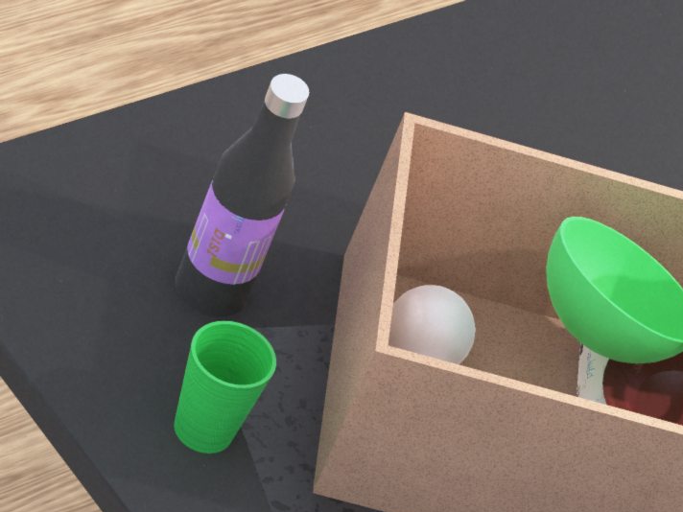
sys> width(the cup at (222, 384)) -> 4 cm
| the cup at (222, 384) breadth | 4 cm |
